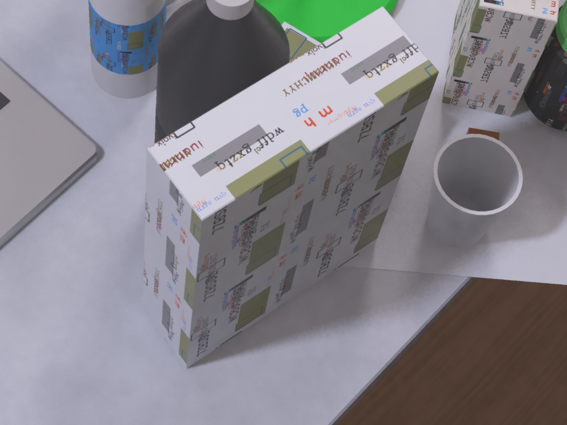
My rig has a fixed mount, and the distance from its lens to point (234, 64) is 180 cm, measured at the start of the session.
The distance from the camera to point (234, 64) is 180 cm.
